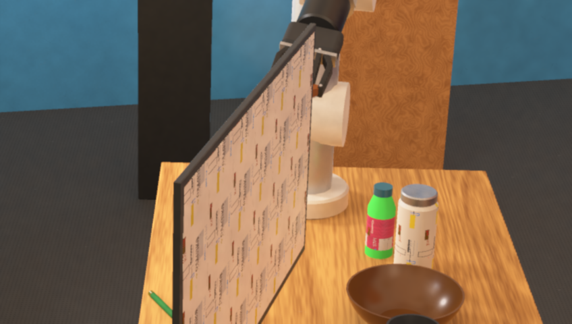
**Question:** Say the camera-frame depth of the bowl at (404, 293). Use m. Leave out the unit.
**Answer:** 2.1

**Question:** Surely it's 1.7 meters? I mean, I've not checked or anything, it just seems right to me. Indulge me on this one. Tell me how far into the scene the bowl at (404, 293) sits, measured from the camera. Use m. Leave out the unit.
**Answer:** 2.1

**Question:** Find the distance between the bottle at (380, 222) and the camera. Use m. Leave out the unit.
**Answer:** 2.21

